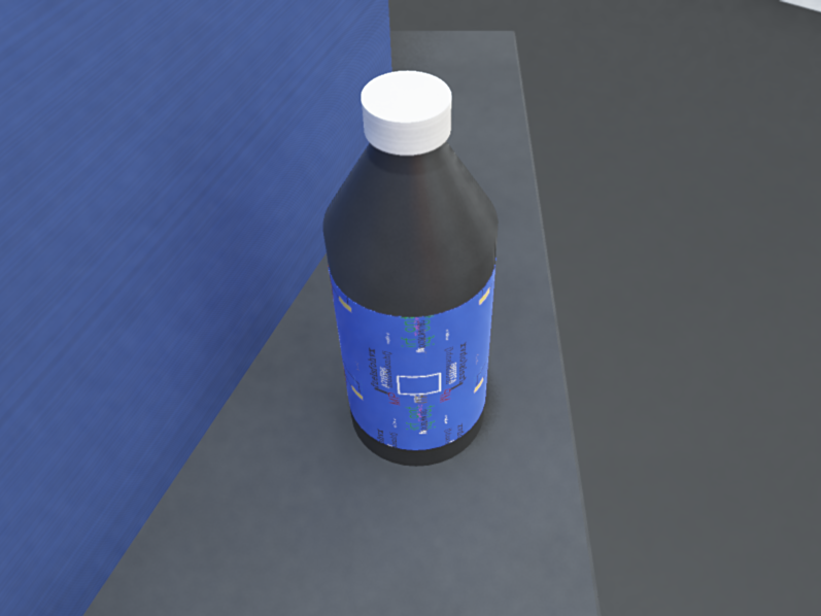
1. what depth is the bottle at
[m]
0.28 meters
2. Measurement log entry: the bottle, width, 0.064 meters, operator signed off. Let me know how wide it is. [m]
0.064 meters
